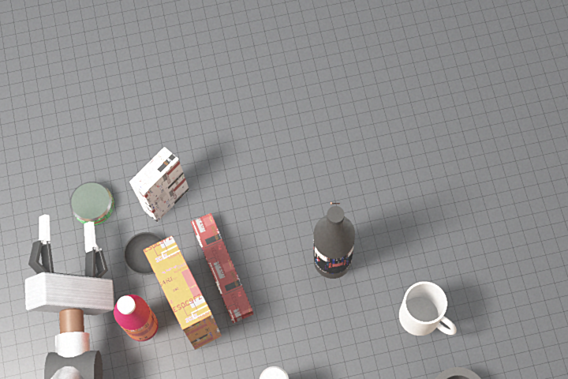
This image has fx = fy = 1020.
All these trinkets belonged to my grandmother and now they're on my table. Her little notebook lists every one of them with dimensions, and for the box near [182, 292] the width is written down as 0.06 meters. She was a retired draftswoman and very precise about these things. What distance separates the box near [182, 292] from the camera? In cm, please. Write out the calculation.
True size ≈ 6.0 cm (given)
Edges: (168, 300), (197, 285)
Apparent size = √((197 − 168)² + (300 − 285)²) = 33 px
Distance = focal length × true size / apparent size = 1020 × 6.0 / 33 = 185.5 cm
